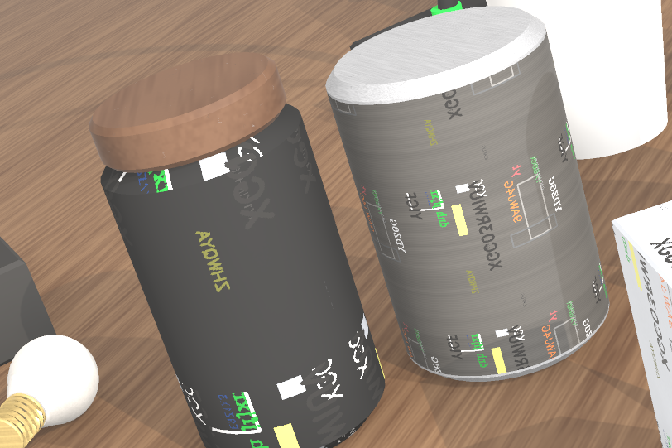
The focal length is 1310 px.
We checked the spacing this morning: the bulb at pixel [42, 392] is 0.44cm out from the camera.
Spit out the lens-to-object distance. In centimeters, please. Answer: Roughly 48cm. The 0.44cm figure must have the wrong number or unit.
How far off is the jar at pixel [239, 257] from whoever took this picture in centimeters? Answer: approximately 40cm
